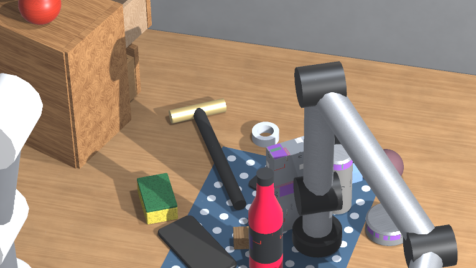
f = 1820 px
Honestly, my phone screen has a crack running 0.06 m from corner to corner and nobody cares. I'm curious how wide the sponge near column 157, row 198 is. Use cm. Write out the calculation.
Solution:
Distance ≈ 334.2 cm
Edges: (141, 203), (173, 193)
Apparent size = sqrt((173 - 141)^2 + (203 - 193)^2) = 34 px
Actual size = distance * apparent size / focal length = 334.2 * 34 / 1820 = 6.2 cm
